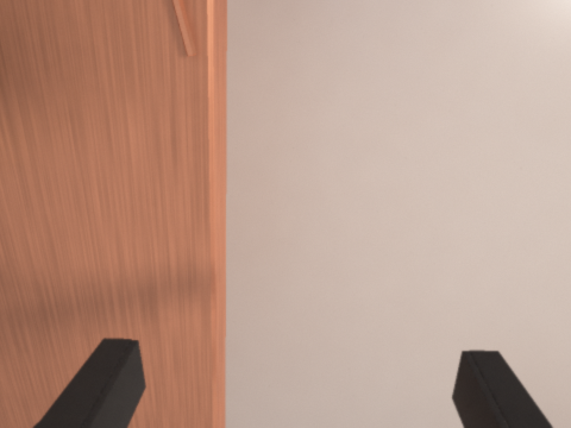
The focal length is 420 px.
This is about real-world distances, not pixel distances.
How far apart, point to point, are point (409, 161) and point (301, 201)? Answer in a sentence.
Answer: The vector from point (409, 161) to point (301, 201) has a length of 254 mm.
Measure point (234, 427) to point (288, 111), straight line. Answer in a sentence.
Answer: Measured in 3D, the distance from point (234, 427) to point (288, 111) is 999 mm.
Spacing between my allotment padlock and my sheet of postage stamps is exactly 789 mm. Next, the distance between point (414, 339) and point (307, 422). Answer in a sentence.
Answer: The vector from point (414, 339) to point (307, 422) has a length of 443 mm.
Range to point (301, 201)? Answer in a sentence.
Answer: Relative to the camera, point (301, 201) sits at a depth of 960 mm.
